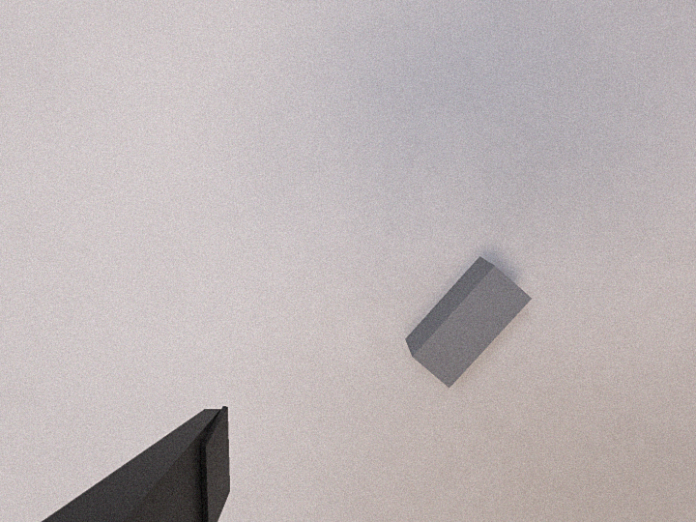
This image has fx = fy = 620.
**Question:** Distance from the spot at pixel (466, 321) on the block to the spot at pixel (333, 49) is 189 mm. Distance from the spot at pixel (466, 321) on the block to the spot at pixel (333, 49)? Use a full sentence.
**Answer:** Between the spot at pixel (466, 321) on the block and the spot at pixel (333, 49), the distance is 189 mm.

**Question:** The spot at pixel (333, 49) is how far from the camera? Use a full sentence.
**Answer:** The spot at pixel (333, 49) has a depth from the camera of 391 mm.

